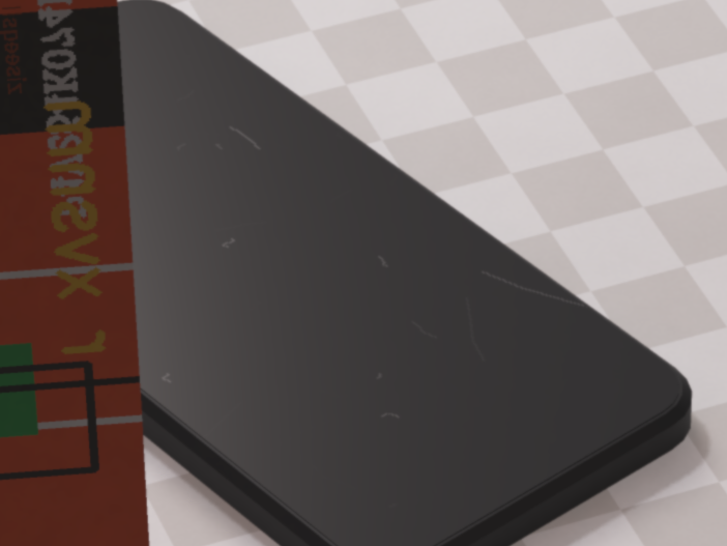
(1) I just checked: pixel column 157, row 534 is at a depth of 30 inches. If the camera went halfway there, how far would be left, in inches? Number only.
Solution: 15
